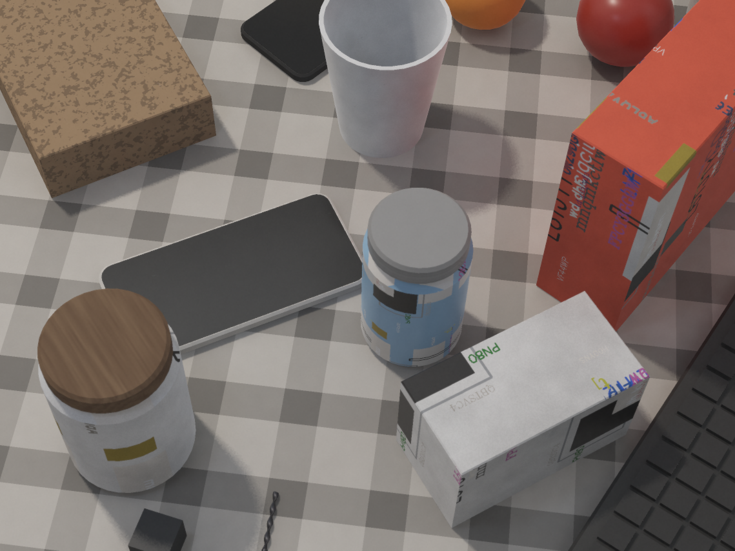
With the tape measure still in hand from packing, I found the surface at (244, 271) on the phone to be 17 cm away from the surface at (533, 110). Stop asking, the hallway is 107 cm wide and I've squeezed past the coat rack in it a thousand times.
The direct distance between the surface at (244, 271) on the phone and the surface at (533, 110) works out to 17 cm.
